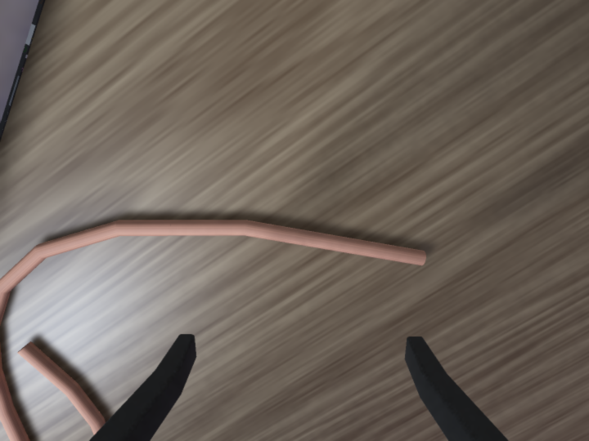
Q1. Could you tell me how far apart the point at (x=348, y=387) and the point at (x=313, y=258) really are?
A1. 74 mm

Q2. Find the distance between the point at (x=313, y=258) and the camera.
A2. 180 mm

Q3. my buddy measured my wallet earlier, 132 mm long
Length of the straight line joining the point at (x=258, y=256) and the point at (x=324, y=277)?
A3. 32 mm

